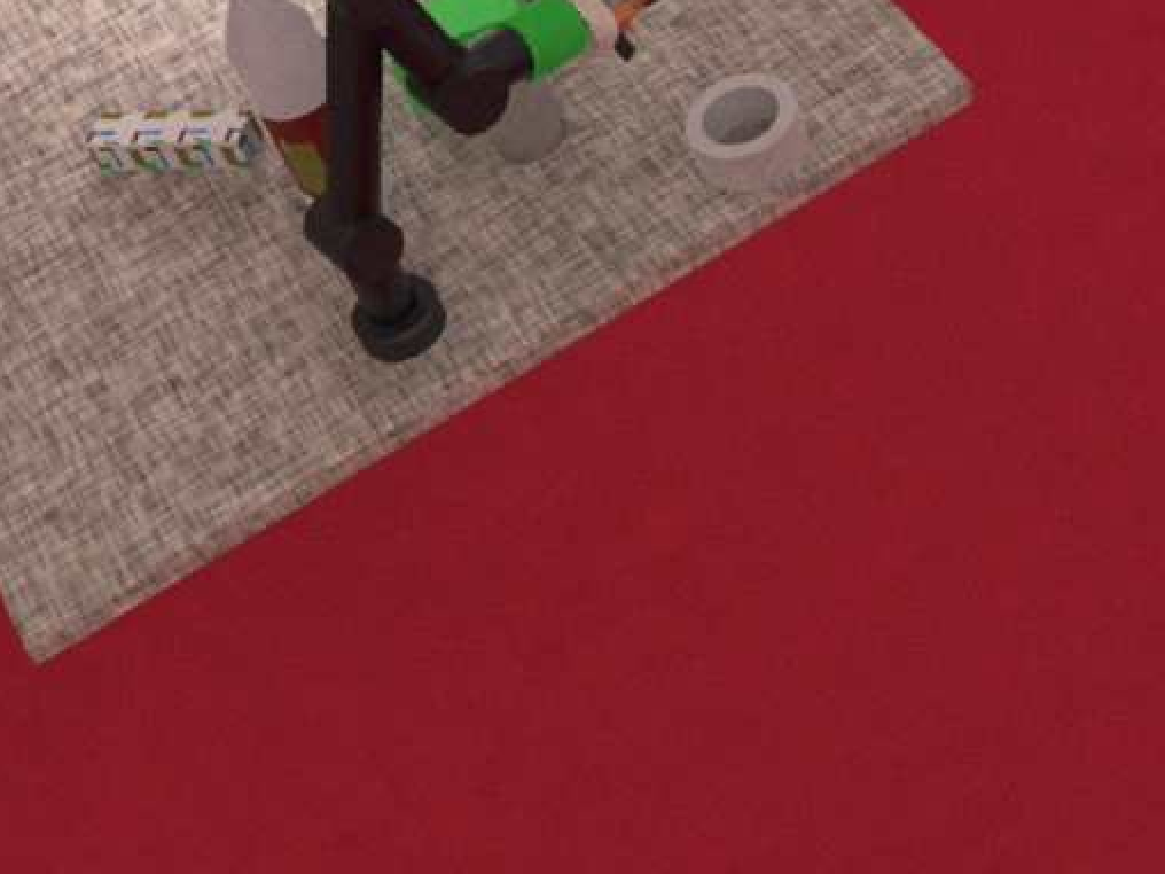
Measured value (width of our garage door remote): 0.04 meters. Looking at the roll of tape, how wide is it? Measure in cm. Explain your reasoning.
Depth: about 307.5 cm
Edges: (696, 152), (798, 111)
Apparent size = sqrt((798 - 696)^2 + (152 - 111)^2) = 110 px
Focal length: about 3280 px
Actual size = depth * apparent size / focal length = 307.5 * 110 / 3280 = 10.3 cm
